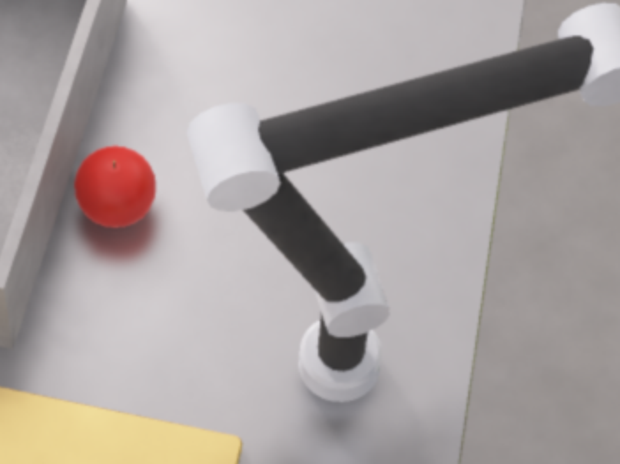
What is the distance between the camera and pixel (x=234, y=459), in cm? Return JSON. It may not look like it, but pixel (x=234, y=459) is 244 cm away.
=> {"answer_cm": 244}
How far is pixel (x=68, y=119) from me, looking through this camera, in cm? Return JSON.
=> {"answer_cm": 253}
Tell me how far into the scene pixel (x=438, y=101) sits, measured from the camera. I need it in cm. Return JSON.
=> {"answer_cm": 211}
